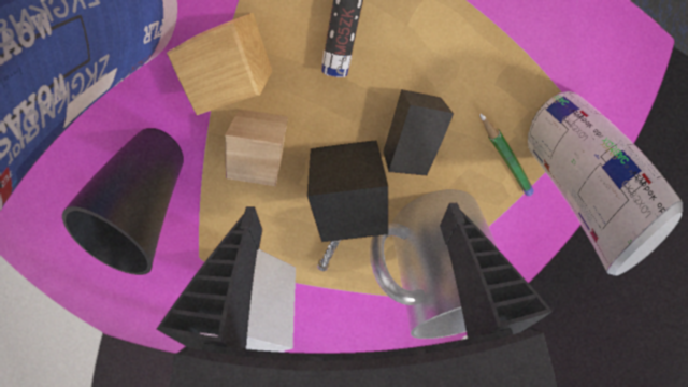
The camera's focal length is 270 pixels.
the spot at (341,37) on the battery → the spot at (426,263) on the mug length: 152 millimeters
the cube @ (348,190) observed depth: 144 millimeters
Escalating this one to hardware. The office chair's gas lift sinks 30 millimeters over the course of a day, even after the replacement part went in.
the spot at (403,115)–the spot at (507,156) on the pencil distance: 97 millimeters
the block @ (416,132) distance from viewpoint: 147 millimeters
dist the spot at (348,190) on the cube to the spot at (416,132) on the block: 51 millimeters
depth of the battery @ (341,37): 114 millimeters
